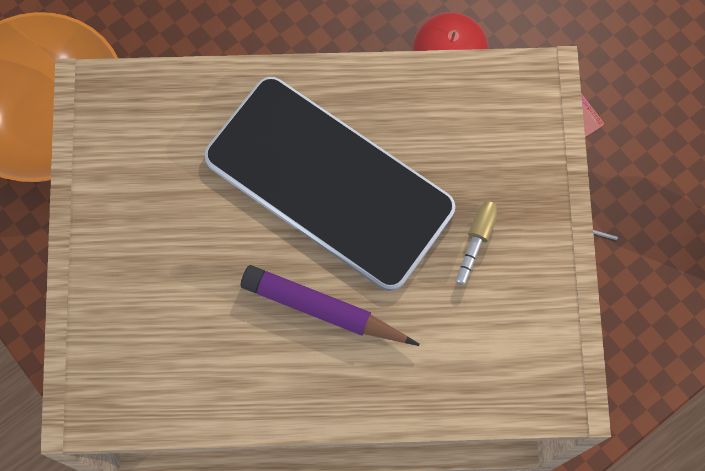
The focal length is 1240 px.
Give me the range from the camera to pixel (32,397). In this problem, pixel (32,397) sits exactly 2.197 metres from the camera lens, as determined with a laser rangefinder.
From what you told me, 2.197 metres.

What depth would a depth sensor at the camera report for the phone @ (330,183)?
That's 0.935 metres.

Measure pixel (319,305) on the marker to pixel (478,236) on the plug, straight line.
I get 0.13 metres.

